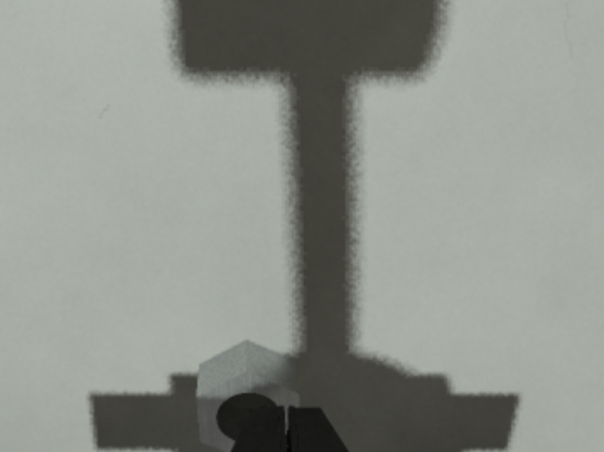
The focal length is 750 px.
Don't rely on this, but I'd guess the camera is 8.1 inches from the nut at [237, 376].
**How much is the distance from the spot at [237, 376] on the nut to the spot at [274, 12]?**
around 3.4 inches

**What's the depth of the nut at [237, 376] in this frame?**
around 7.2 inches

